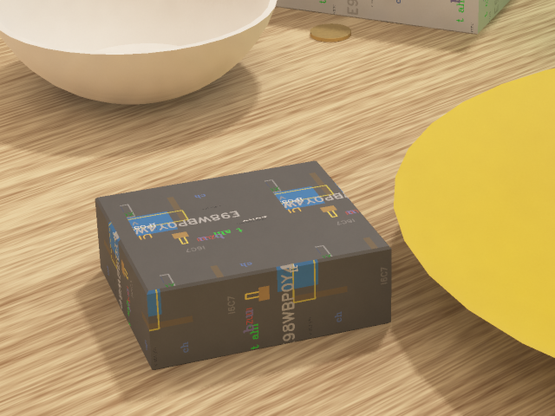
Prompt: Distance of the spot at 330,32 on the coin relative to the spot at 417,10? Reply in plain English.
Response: It comes to 1.7 inches.

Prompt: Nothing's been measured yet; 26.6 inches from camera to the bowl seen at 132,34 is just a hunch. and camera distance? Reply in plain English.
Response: It's 29.1 inches away.

